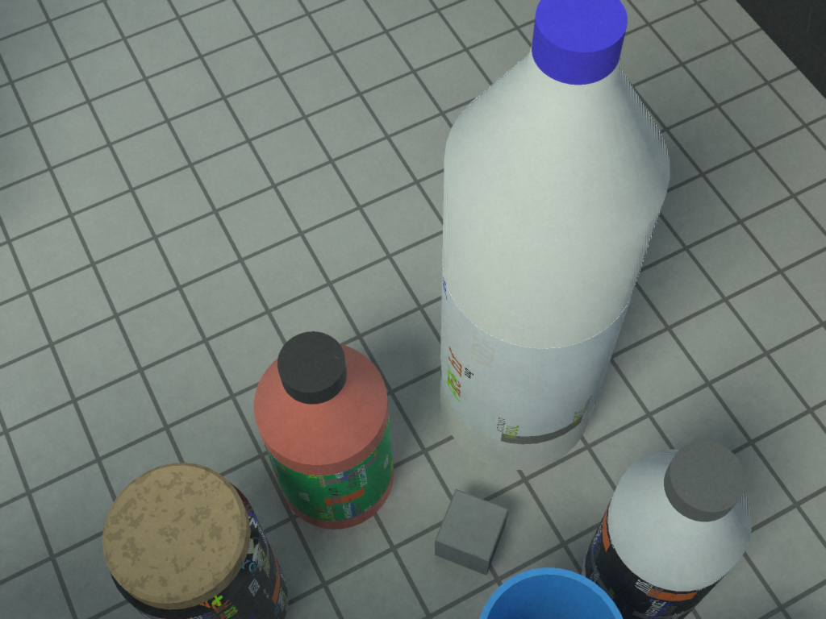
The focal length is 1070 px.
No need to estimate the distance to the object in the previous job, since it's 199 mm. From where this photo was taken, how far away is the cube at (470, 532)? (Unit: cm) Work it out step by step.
Actual span ≈ 3.1 cm
Edges: (443, 521), (498, 542)
Apparent span = √((498 - 443)² + (542 - 521)²) = 59 px
Distance = focal length · actual span / apparent span = 1070 · 3.1 / 59 = 56.2 cm
